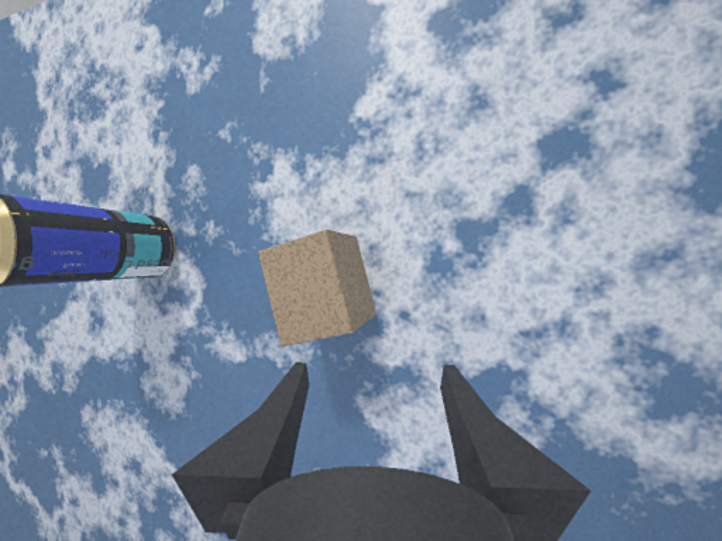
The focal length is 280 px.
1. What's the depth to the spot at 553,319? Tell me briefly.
The camera is separated from the spot at 553,319 by 19.9cm.
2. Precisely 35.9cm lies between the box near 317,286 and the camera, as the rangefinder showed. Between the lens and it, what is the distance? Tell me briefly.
The distance between the lens and the box near 317,286 is 35.9cm.
